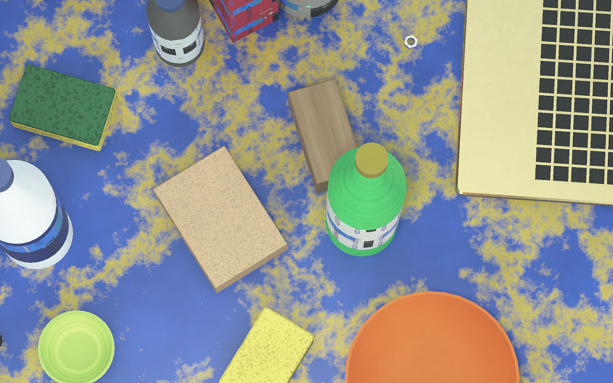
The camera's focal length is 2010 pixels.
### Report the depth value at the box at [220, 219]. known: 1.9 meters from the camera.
1.9 meters

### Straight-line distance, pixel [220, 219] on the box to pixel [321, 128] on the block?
Around 0.13 meters

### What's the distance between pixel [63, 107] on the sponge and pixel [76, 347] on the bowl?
Around 0.23 meters

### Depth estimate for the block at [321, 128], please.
Around 1.91 meters

